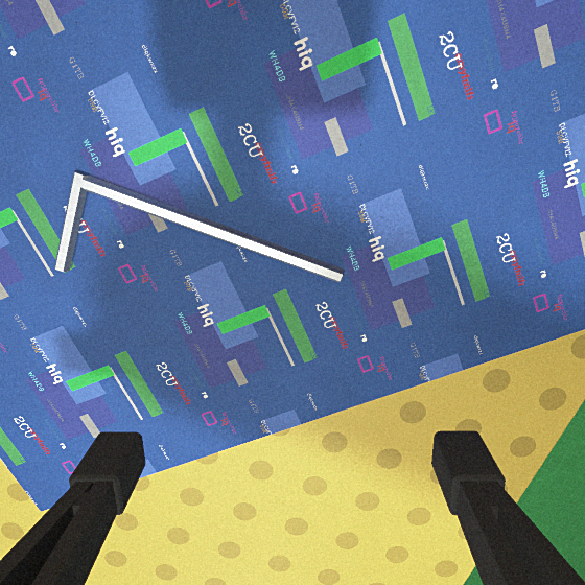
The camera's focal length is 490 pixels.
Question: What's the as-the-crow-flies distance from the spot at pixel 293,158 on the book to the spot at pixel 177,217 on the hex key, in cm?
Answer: approx. 3.3 centimetres

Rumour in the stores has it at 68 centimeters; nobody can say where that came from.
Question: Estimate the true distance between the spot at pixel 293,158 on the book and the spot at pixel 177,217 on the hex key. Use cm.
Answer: approx. 3.3 centimetres

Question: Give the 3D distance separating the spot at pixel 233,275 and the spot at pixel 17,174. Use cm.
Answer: approx. 6 centimetres

